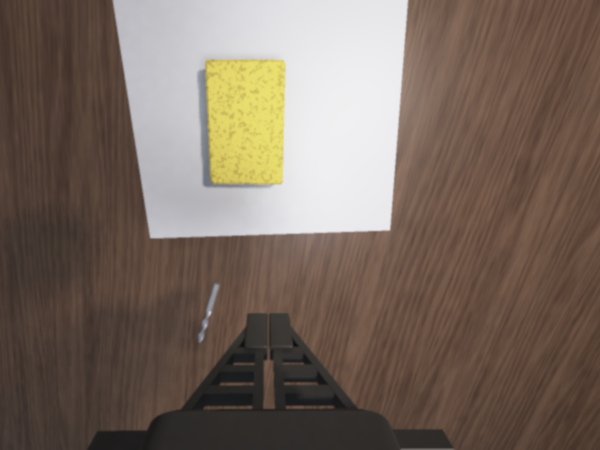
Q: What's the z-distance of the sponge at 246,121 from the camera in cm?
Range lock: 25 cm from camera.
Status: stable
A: 25
